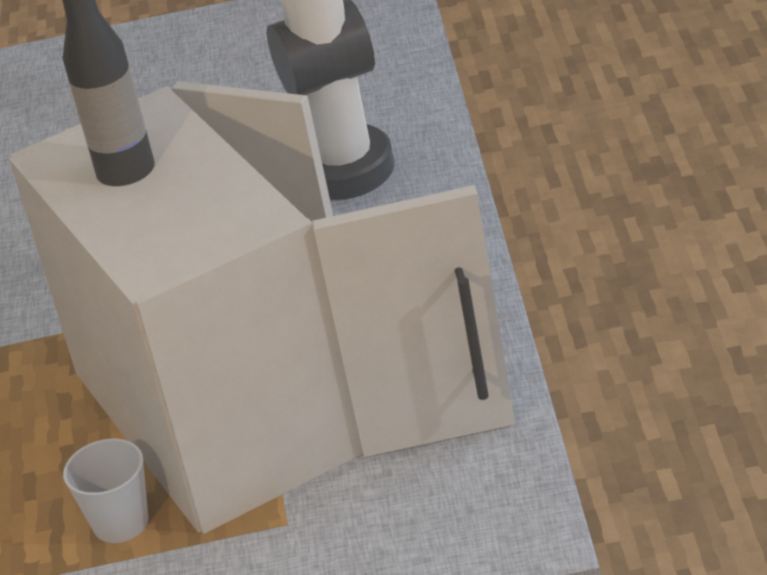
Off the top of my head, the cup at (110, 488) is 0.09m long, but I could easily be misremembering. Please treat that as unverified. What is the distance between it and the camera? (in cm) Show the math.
Actual size ≈ 10.1 cm
Edge pixels: (91, 443), (137, 535)
Apparent size = √((137 − 91)² + (535 − 443)²) = 103 px
Focal length ≈ 2140 px
Depth = focal length × actual size ÷ apparent size = 2140 × 10.1 ÷ 103 = 209.8 cm
